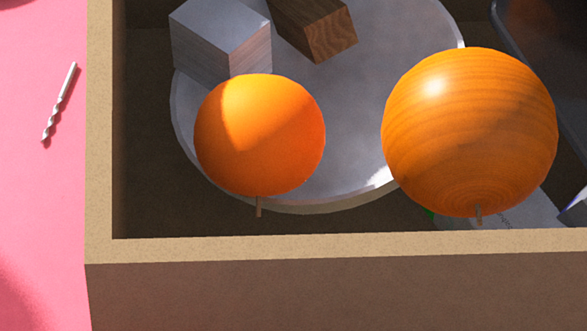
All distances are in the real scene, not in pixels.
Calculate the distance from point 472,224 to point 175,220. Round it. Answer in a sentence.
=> Taking depth into account, point 472,224 and point 175,220 are 16 cm apart.
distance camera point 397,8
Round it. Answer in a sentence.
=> The depth of point 397,8 is 94 cm.
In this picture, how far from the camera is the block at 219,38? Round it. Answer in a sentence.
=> Along the camera's viewing axis, the block at 219,38 is 89 cm out.
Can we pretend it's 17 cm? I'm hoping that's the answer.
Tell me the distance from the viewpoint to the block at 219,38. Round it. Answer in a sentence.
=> The range from the camera to the block at 219,38 is 89 cm.
